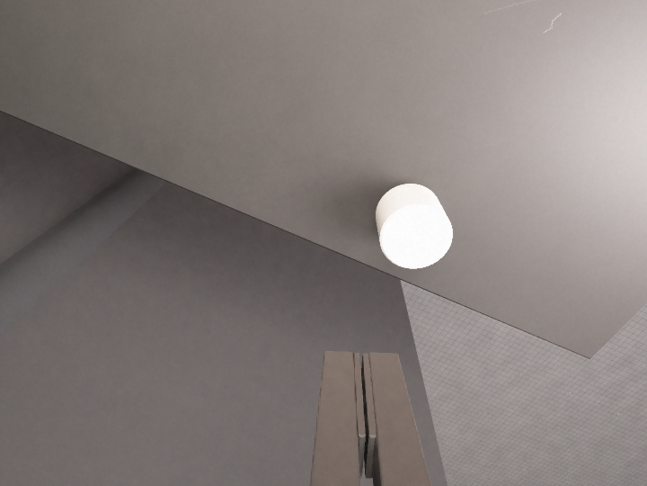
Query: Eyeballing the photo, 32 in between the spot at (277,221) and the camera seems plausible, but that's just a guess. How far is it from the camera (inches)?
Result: Close to 13.5 in.
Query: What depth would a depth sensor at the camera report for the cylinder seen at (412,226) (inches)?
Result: The camera is 11.6 in from the cylinder seen at (412,226).
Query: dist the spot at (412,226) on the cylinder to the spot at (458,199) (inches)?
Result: 2.4 in or so.
